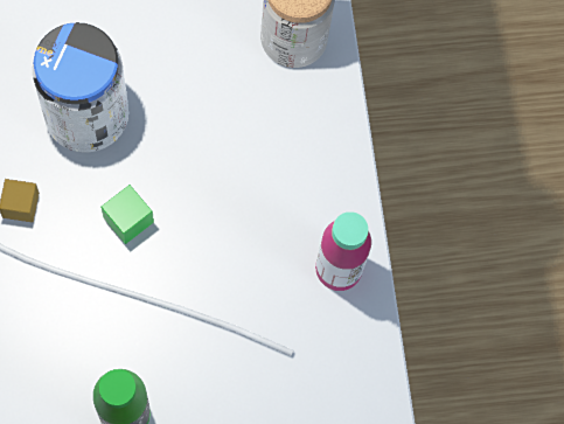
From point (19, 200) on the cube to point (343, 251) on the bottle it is 0.31 metres.
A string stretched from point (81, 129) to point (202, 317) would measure 0.21 metres.
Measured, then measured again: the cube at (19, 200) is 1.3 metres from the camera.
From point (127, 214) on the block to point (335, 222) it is 0.2 metres.
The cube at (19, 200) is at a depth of 1.3 metres.
